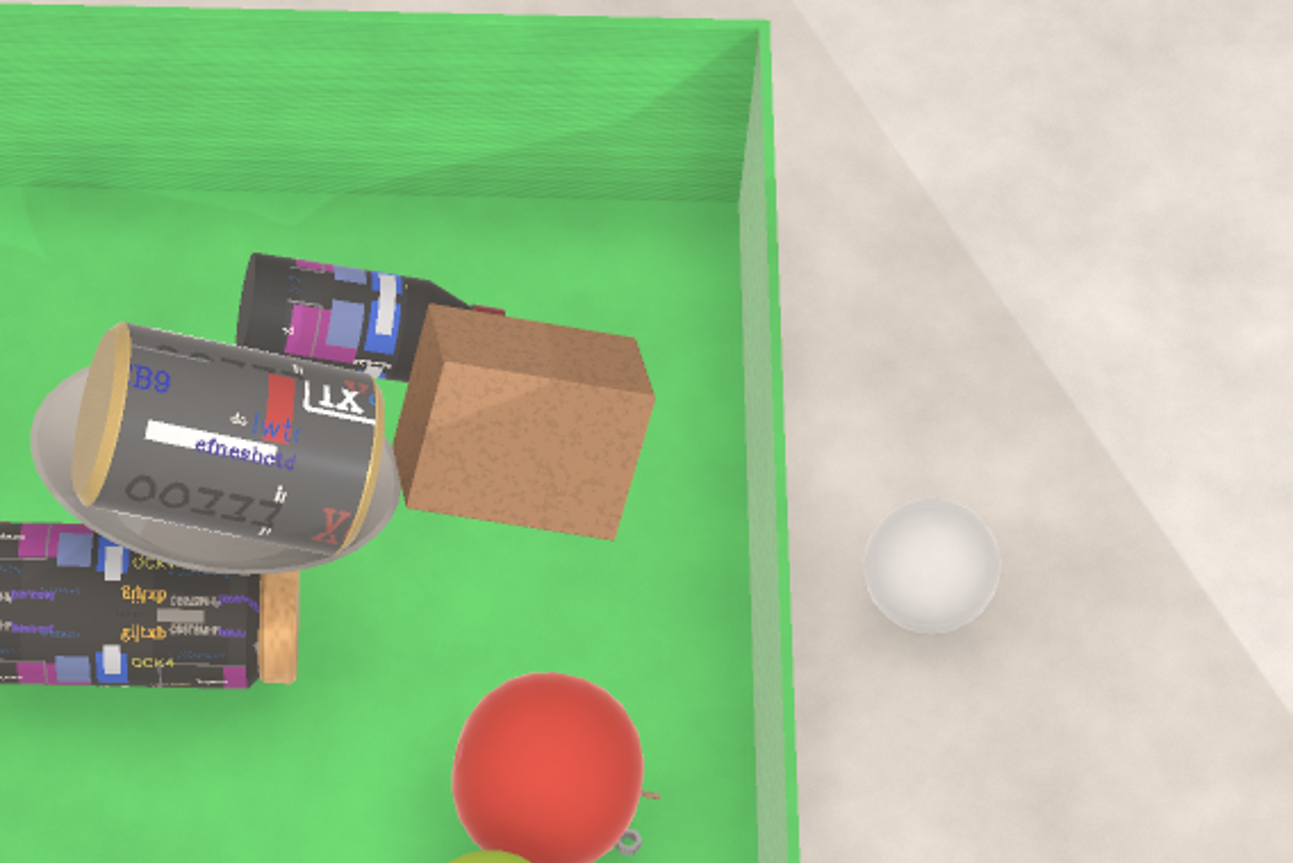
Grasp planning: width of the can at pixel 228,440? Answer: 0.07 m
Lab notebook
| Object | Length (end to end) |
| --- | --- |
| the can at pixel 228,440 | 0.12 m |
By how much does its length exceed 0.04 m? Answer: 0.08 m
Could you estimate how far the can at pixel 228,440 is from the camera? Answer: 1.72 m
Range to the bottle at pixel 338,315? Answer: 1.84 m
